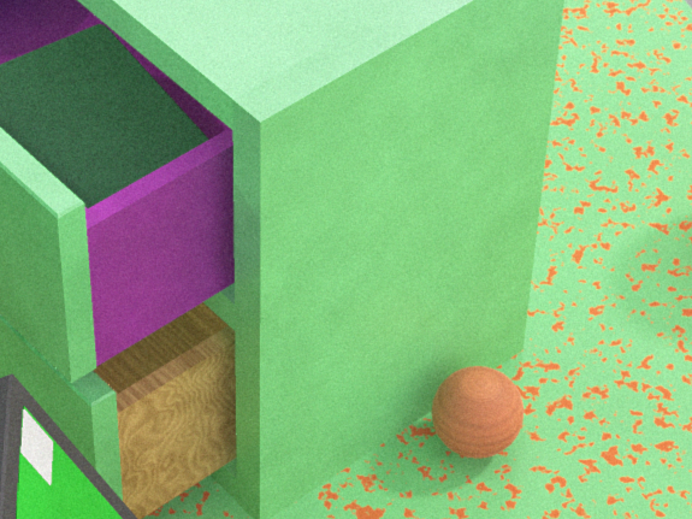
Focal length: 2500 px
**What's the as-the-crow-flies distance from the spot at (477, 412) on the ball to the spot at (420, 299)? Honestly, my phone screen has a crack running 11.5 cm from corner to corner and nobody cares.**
5.7 cm

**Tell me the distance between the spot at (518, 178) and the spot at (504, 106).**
5 cm

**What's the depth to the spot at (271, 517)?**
106.2 cm

